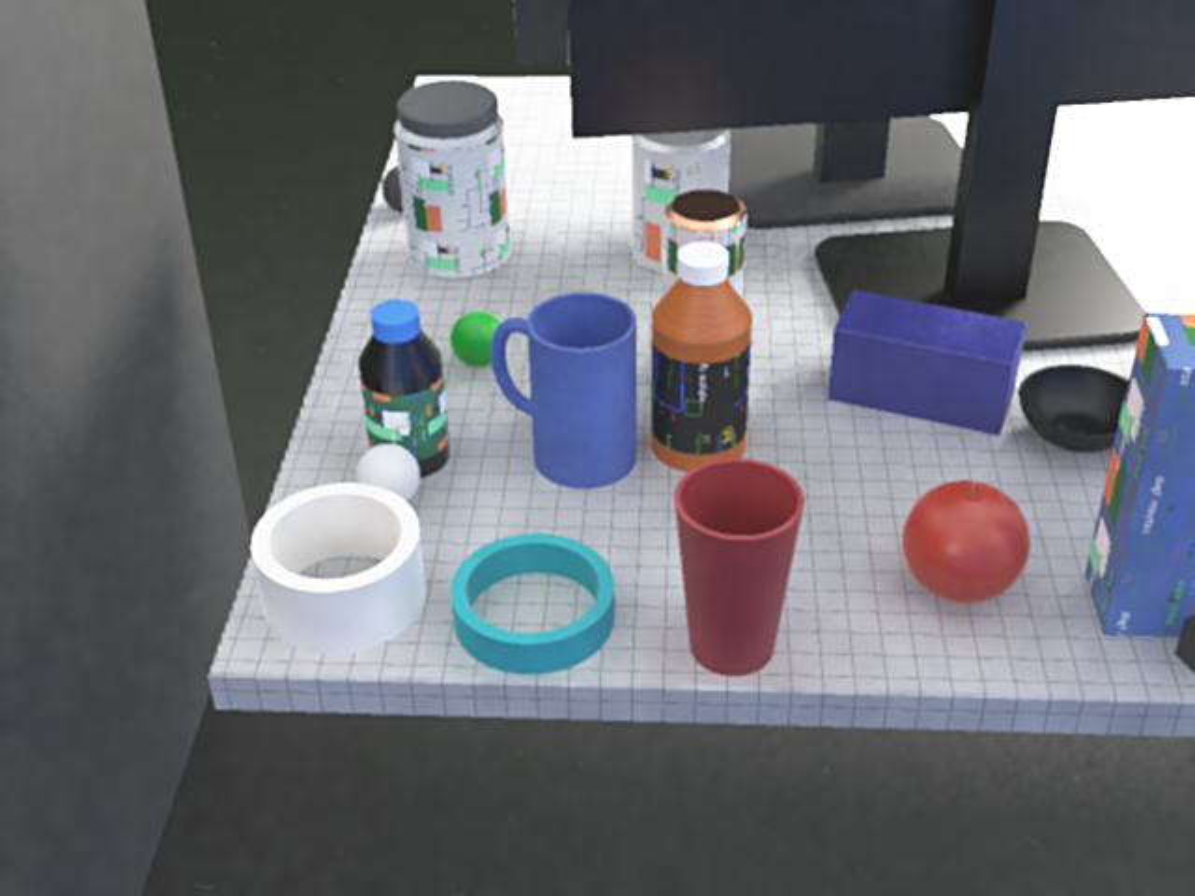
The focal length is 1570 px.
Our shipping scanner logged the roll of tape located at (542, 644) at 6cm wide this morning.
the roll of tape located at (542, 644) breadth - 6cm
